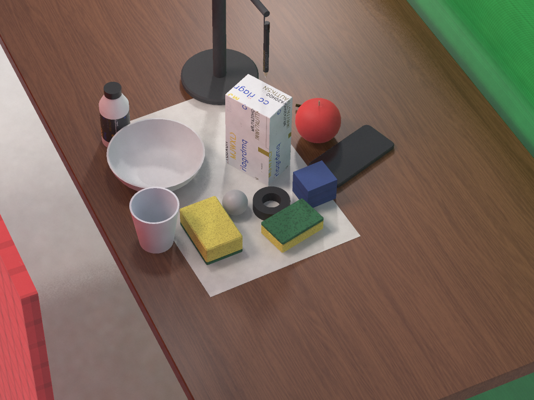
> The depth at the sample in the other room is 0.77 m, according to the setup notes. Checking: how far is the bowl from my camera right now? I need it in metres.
2.66 m.
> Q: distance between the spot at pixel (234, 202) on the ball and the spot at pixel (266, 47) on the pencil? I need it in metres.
0.26 m.
